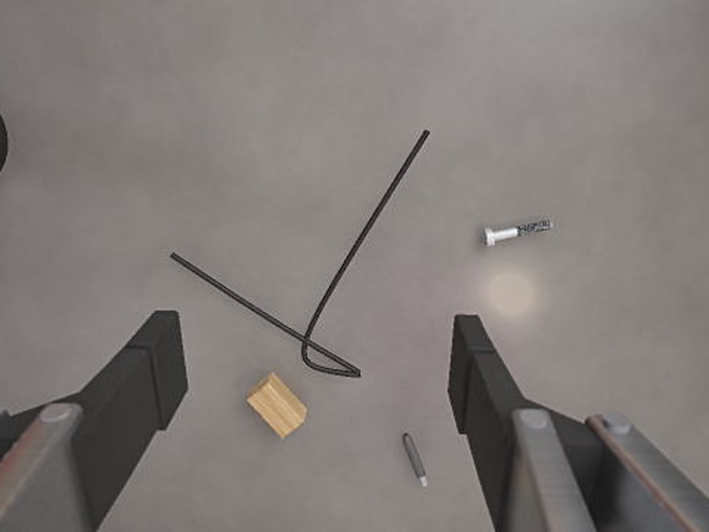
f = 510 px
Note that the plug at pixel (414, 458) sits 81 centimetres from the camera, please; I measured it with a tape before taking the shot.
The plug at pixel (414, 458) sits 81 centimetres from the camera.
